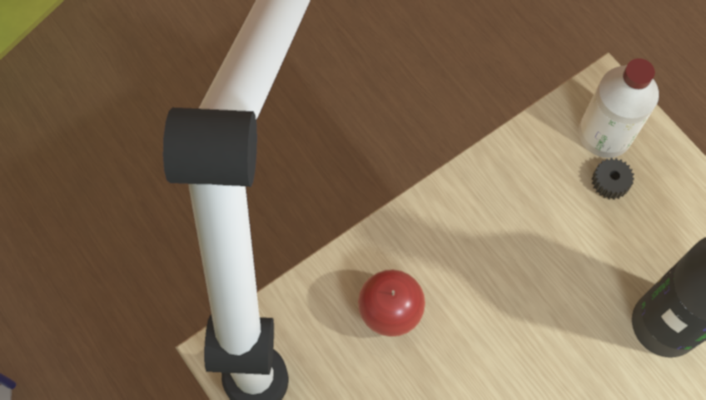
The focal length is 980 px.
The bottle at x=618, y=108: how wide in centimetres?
Around 6.2cm
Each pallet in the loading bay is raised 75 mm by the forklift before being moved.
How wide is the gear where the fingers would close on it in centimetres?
Around 4.3cm
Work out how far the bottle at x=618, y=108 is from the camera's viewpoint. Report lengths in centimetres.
Around 103.9cm
